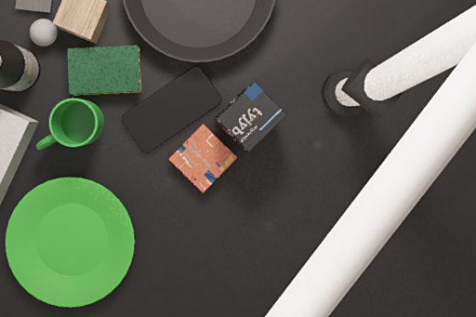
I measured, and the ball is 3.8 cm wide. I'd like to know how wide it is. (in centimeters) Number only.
3.8

